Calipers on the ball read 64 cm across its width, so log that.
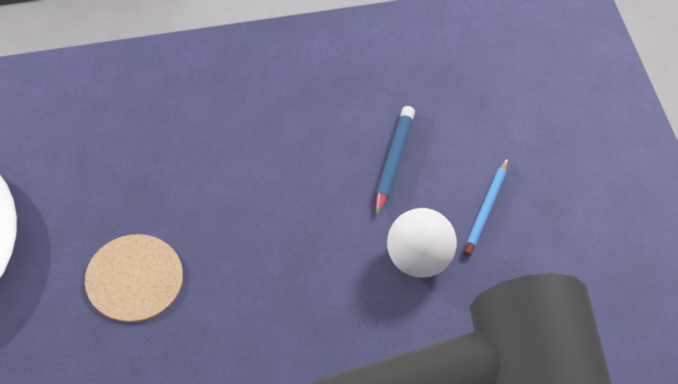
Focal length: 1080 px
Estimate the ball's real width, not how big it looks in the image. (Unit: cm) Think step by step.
64 cm can't be right, so I'll go by the picture.
Depth: about 103.0 cm
Opposite edges: (397, 219), (445, 267)
Span in the image = sqrt((445 - 397)^2 + (267 - 219)^2) = 68 px
Actual span = depth * span in the image / focal length = 103.0 * 68 / 1080 = 6.5 cm
